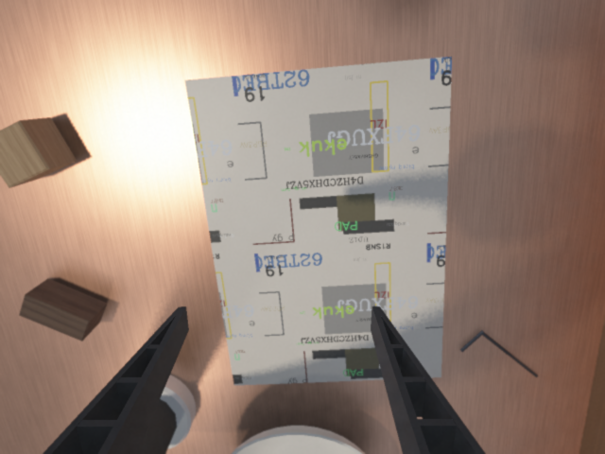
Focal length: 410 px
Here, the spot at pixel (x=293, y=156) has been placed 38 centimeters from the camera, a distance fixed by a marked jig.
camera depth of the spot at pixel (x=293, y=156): 38 centimeters
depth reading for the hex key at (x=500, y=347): 43.3 centimeters
